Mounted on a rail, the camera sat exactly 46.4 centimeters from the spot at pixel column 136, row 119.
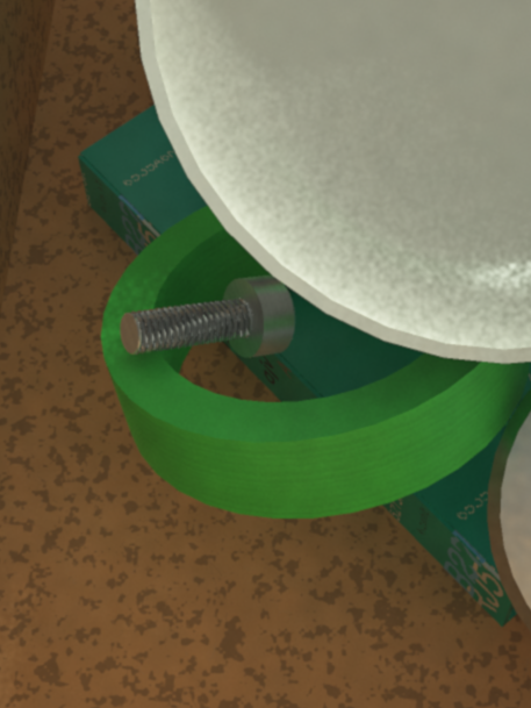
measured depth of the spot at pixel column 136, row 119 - 46.4 centimeters
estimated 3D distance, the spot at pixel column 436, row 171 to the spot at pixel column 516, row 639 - 13.3 centimeters
